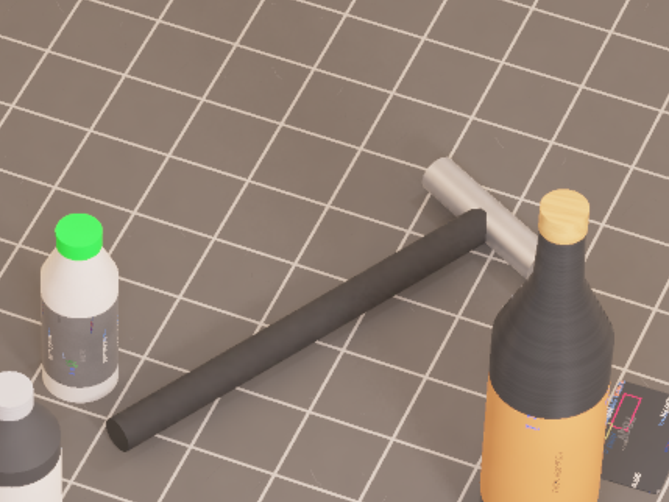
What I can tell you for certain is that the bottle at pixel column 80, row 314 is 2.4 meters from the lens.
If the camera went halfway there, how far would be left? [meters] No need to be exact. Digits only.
1.2
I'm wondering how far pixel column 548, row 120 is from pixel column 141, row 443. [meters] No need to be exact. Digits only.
0.3
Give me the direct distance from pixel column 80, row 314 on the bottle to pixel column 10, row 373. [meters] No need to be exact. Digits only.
0.1
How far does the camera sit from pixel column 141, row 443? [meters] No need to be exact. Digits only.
2.4
